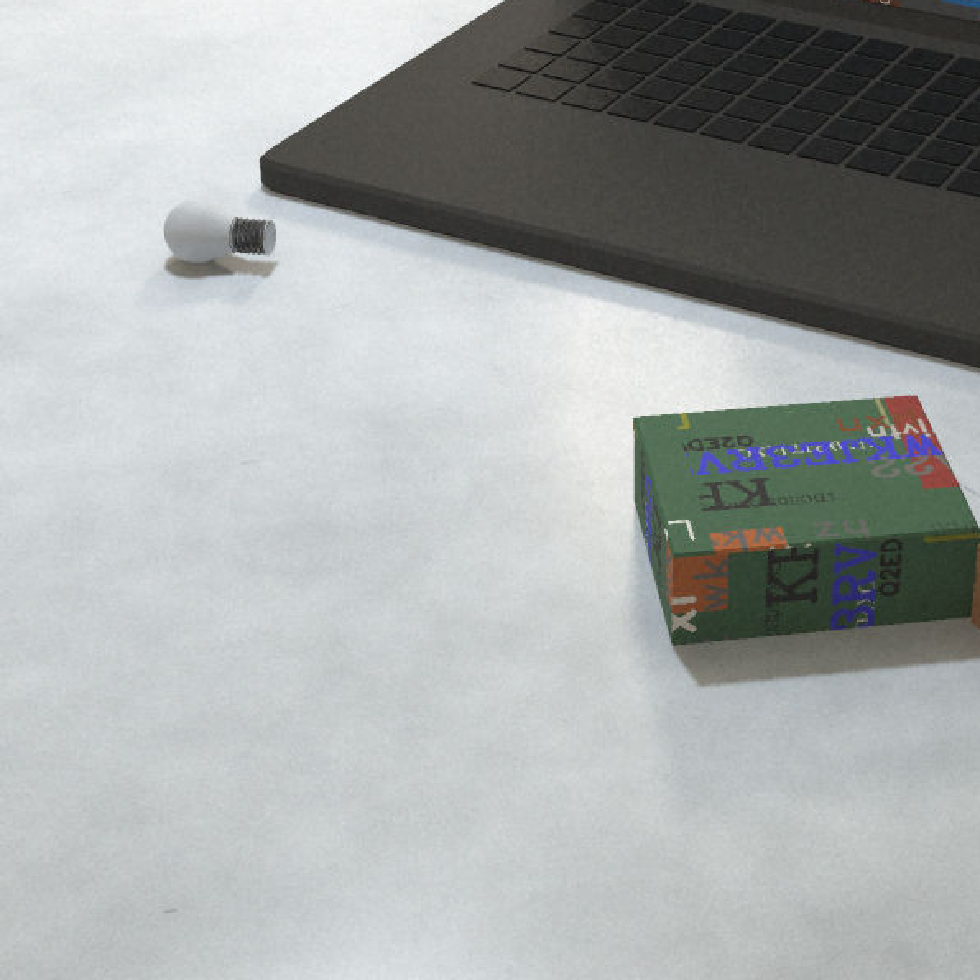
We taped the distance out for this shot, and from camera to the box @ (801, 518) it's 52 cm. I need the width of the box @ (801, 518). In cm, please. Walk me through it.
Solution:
Depth = 52.0 cm (given)
Edges: (643, 532), (966, 501)
Size in pixels = sqrt((966 - 643)^2 + (532 - 501)^2) = 324 px
Focal length: about 2390 px
True size = depth * size in pixels / focal length = 52.0 * 324 / 2390 = 7.0 cm
